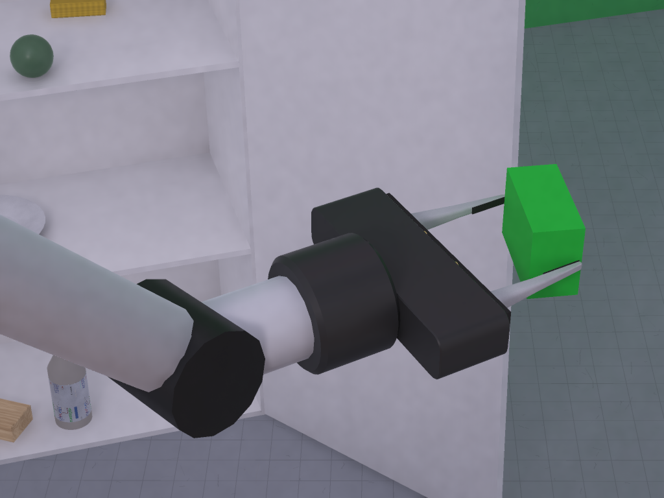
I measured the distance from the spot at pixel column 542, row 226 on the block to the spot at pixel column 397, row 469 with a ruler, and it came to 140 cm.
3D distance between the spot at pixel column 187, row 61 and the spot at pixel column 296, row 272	127.6 cm
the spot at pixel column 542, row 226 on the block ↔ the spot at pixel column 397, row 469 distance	140 cm
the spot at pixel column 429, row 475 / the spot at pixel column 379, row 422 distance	10.6 cm
